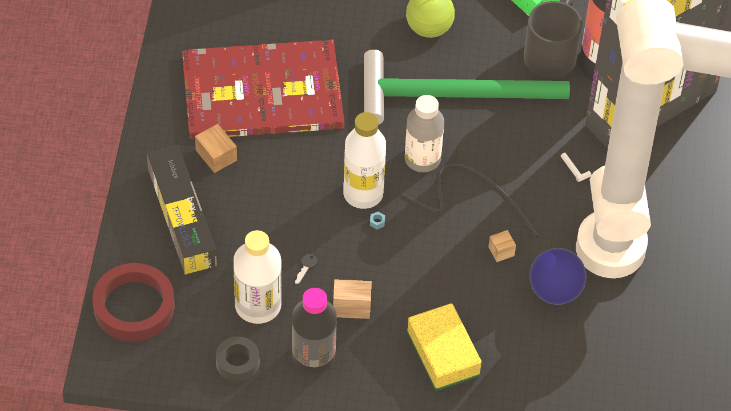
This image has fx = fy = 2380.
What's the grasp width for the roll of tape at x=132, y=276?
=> The span of the roll of tape at x=132, y=276 from edge to edge is 0.3 feet.
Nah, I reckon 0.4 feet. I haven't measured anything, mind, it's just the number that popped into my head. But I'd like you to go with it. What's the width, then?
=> The roll of tape at x=132, y=276 measures 0.3 feet across.
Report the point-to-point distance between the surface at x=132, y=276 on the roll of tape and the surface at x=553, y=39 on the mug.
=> Going straight from the surface at x=132, y=276 on the roll of tape to the surface at x=553, y=39 on the mug covers 2.3 feet.
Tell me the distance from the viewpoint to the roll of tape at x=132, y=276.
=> The roll of tape at x=132, y=276 has a depth from the camera of 10.1 feet.
